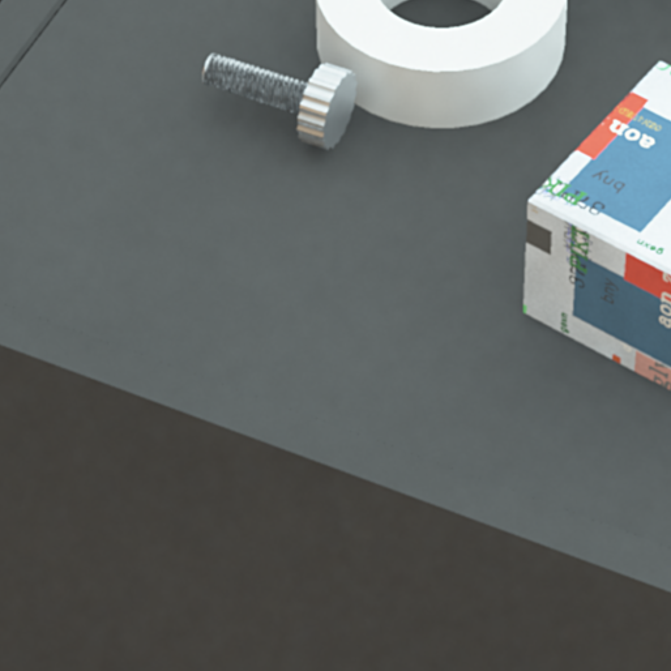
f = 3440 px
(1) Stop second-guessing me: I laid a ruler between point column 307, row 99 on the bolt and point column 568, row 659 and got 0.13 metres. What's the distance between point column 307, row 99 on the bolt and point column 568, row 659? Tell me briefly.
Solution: 0.13 metres, as you mentioned.
